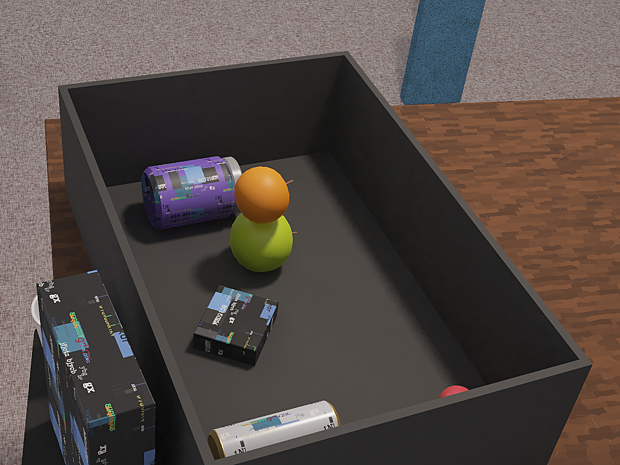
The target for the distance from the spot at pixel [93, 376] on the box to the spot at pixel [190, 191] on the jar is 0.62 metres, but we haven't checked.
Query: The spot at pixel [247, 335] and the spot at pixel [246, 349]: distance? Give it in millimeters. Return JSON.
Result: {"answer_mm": 21}
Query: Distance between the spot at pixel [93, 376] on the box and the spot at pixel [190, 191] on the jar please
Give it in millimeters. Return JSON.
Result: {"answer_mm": 447}
